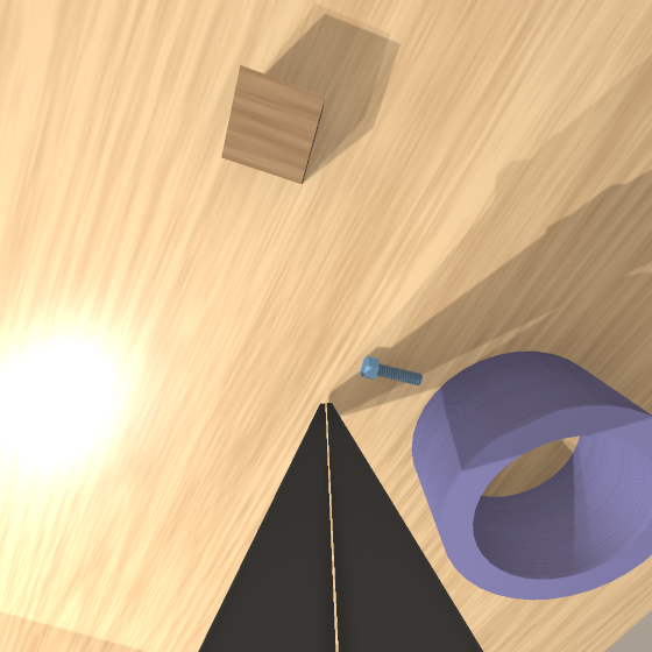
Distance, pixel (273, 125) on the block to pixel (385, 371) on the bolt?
11.1cm.
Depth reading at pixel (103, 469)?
19.9cm.
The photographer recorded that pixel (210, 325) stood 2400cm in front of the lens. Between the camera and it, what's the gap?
I think there's been a mix-up: it looks like 17.4cm, not 2400cm.
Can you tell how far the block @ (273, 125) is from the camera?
12.3cm.
